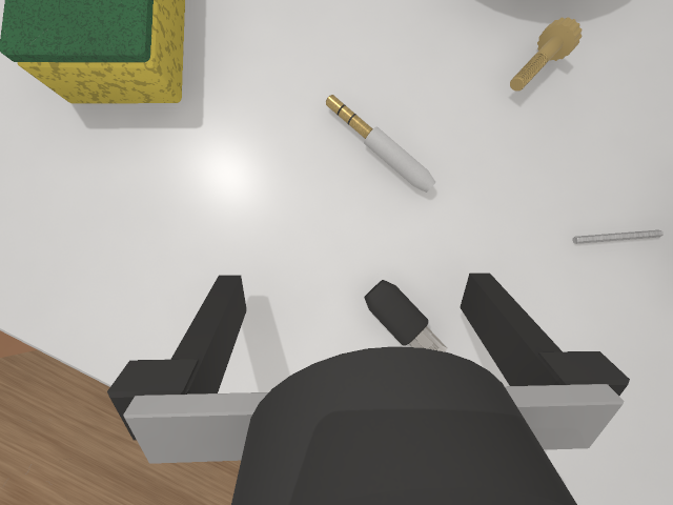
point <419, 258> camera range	15 cm
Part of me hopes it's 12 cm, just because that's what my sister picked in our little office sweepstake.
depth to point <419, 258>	15 cm
